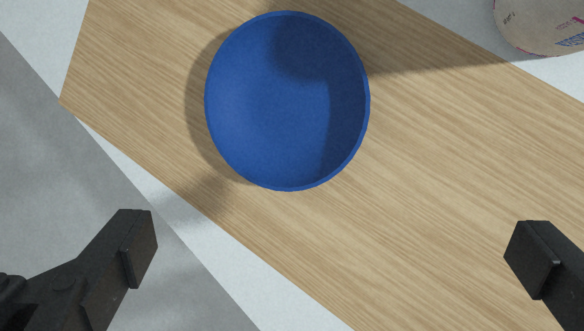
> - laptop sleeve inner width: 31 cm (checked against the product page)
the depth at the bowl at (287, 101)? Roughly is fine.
27 cm
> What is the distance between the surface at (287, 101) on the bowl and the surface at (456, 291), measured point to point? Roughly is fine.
18 cm
